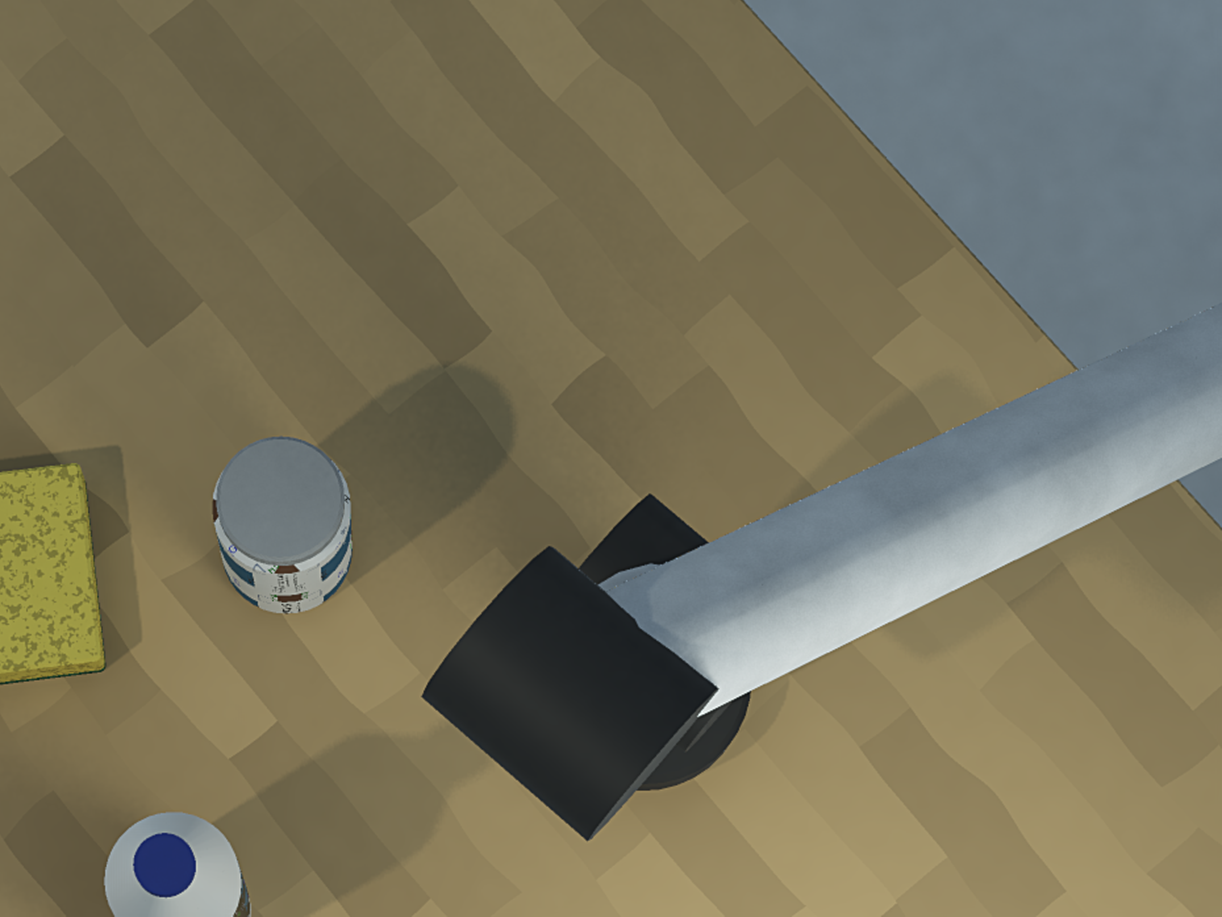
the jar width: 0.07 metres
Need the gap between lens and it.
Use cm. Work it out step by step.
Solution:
Physical size ≈ 7.0 cm, as given
Endpoints: (215, 527), (351, 522)
Apparent size = √((351 - 215)² + (527 - 522)²) = 136 px
Focal length ≈ 3390 px
Depth = focal length · physical size / apparent size = 3390 · 7.0 / 136 = 174.5 cm
